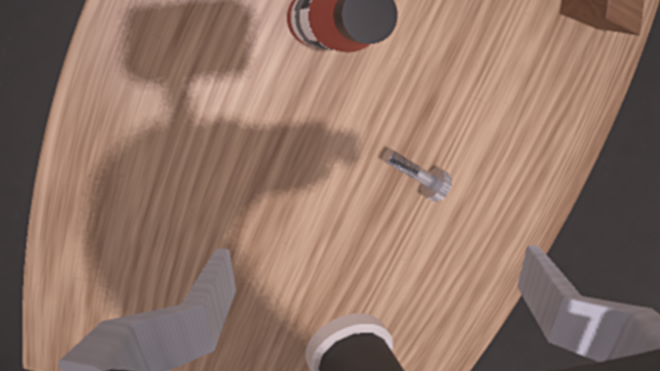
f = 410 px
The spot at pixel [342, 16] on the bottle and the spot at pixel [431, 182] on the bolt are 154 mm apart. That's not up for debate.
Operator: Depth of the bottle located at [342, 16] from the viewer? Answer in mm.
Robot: 155 mm
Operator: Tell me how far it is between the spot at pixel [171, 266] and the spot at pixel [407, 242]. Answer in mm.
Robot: 176 mm
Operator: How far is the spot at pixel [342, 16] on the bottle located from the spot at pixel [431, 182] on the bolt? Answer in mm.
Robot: 154 mm
